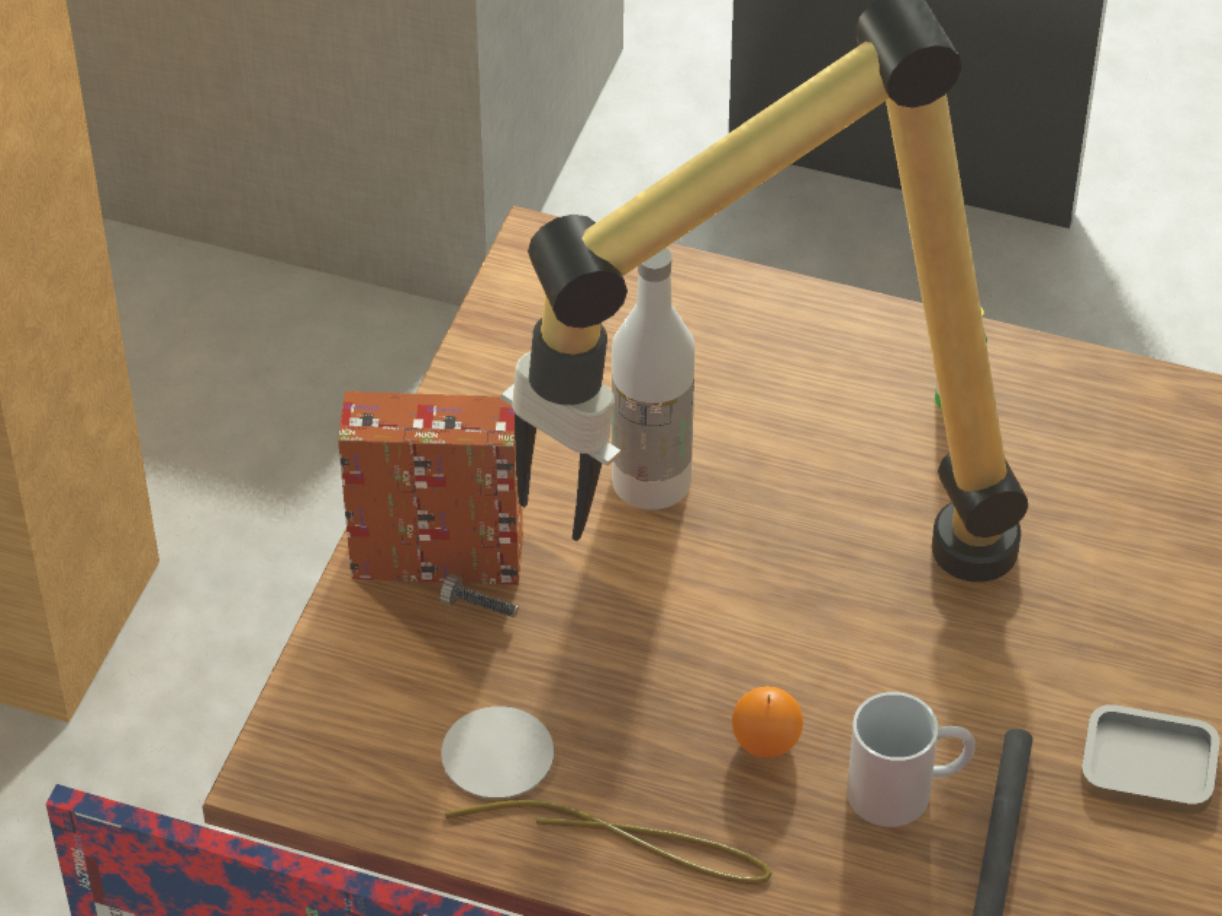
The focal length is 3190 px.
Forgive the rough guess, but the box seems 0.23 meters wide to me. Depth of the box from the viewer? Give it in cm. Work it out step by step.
Physical size ≈ 15.7 cm
Edges: (342, 485), (516, 490)
Size in the image = √((516 - 342)² + (490 - 485)²) = 174 px
Distance = focal length · physical size / size in the image = 3190 · 15.7 / 174 = 287.8 cm
